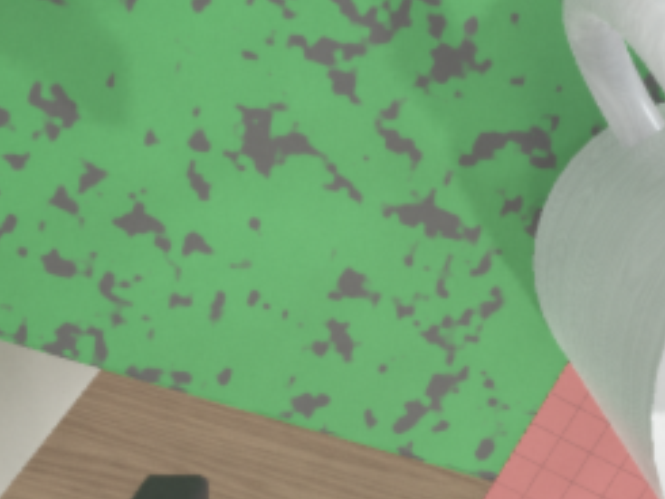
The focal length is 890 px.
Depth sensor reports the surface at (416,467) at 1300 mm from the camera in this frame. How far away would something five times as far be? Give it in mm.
6500
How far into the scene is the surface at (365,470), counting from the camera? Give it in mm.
1303
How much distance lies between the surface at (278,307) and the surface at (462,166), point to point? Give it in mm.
61
